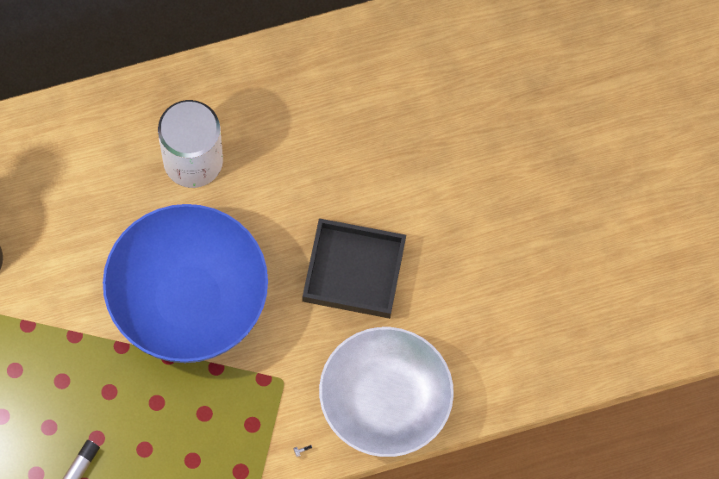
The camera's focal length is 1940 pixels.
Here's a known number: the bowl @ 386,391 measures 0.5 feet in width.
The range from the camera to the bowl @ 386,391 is 7.3 feet.
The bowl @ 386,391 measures 0.5 feet across.
